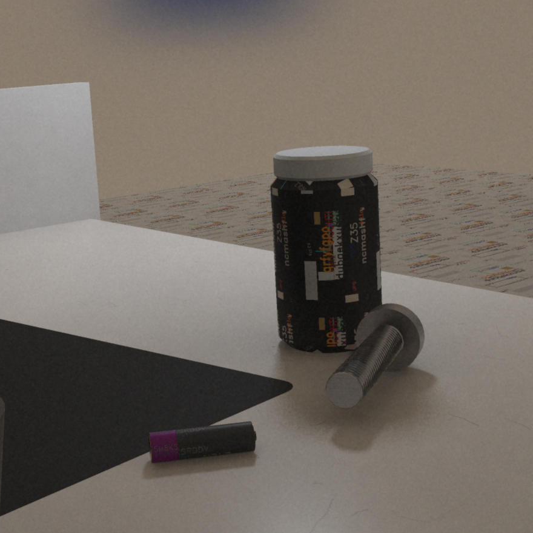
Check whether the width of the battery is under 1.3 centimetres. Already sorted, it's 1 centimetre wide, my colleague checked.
yes
